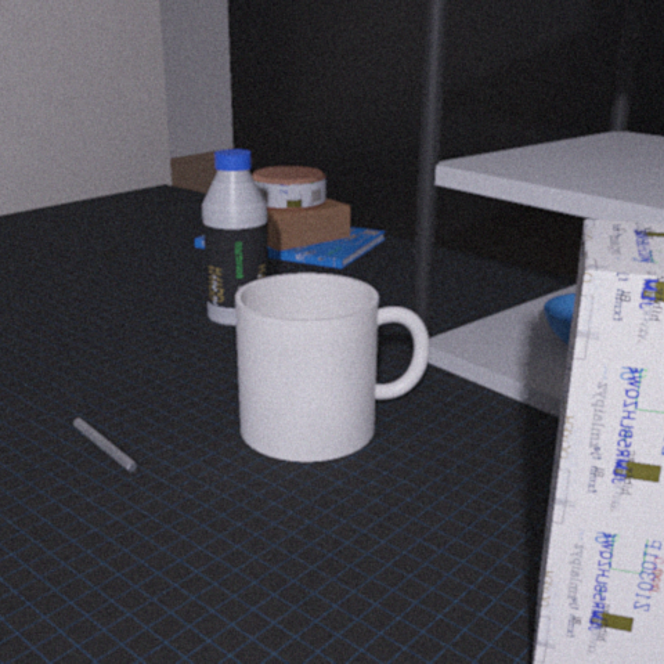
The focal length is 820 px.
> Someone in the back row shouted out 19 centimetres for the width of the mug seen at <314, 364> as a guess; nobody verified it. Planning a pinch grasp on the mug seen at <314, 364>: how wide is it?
12.4 centimetres
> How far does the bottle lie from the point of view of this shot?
68.7 centimetres
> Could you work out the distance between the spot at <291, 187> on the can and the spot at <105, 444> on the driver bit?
45.4 centimetres
